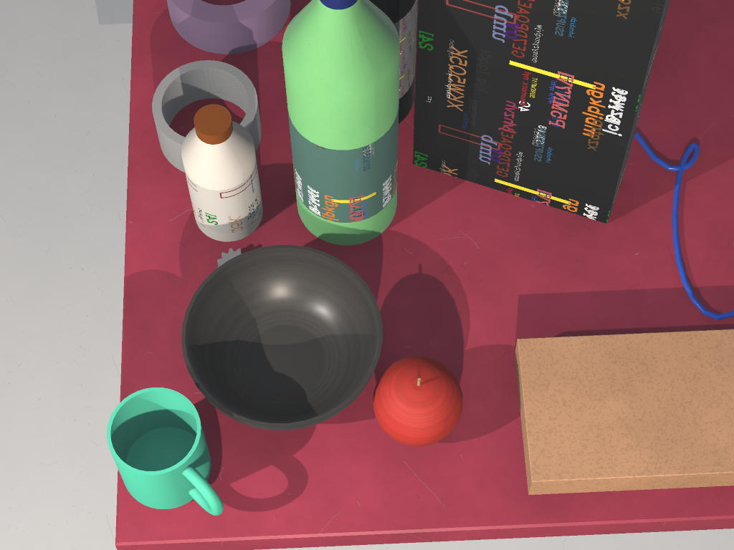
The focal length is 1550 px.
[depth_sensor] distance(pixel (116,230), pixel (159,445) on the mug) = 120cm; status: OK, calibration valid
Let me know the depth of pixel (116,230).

about 253.6cm

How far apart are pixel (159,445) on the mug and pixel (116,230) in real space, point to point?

120cm

